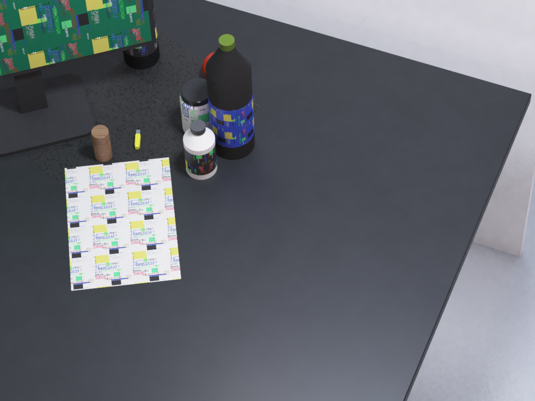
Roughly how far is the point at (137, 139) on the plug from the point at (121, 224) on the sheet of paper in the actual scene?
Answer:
20 cm
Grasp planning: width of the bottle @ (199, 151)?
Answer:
6 cm
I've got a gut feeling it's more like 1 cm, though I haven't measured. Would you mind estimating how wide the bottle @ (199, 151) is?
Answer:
6 cm
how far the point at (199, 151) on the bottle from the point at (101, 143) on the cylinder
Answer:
21 cm
